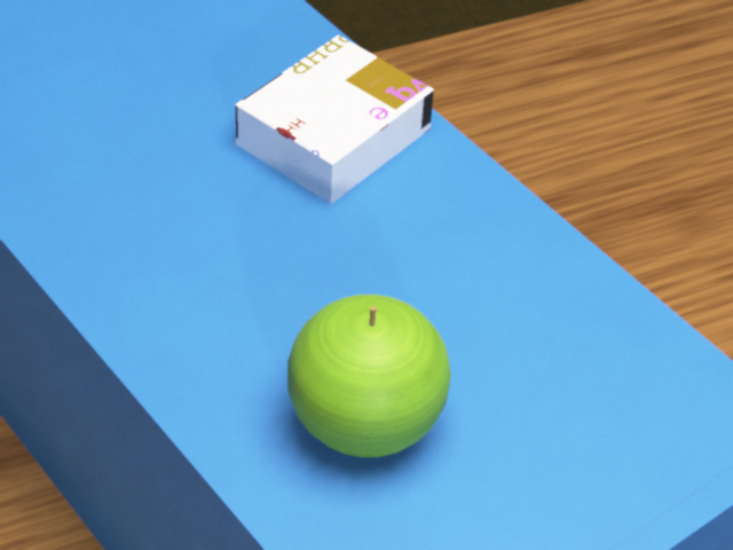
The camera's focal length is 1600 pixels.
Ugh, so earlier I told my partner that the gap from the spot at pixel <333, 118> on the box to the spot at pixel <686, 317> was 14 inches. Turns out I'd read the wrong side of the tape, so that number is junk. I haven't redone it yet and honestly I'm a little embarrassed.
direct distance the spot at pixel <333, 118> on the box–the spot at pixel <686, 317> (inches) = 13
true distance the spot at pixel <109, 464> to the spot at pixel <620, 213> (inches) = 17.7
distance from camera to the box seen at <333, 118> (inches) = 33
